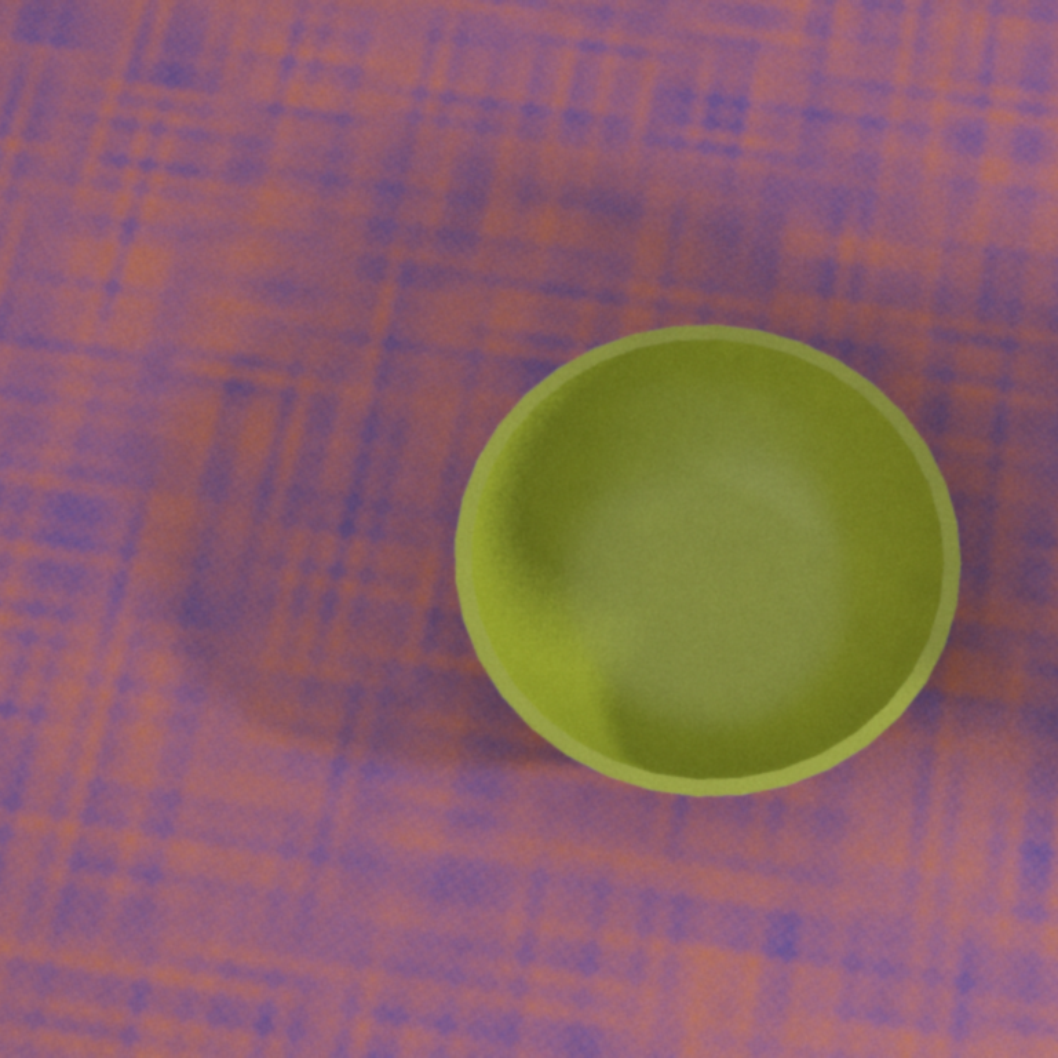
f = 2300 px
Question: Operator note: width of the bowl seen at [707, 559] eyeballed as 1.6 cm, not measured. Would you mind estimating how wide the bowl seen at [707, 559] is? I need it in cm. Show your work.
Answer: Depth ≈ 42.3 cm
Edges: (456, 560), (959, 560)
Apparent span = 959 - 456 = 503 px
Physical span = depth · apparent span / focal length = 42.3 · 503 / 2300 = 9.3 cm
